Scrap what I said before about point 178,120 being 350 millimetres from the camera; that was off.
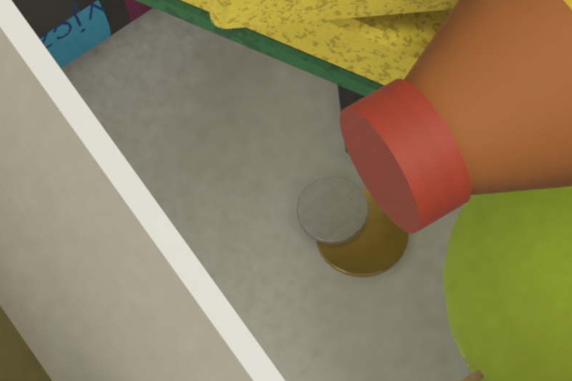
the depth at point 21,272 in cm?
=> 84.2
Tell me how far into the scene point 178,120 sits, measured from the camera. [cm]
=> 92.2
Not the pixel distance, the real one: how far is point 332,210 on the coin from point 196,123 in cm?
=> 4.5
